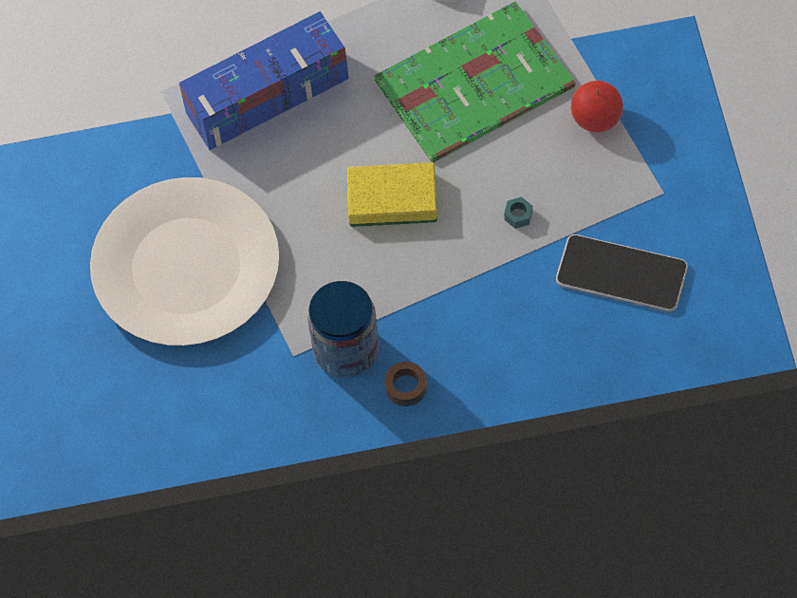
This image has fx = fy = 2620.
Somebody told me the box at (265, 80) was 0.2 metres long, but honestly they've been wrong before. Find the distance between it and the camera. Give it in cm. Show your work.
Actual size ≈ 21.3 cm
Edges: (190, 118), (340, 42)
Size in the image = sqrt((340 - 190)^2 + (118 - 42)^2) = 168 px
Depth = focal length * actual size / size in the image = 2620 * 21.3 / 168 = 332.2 cm
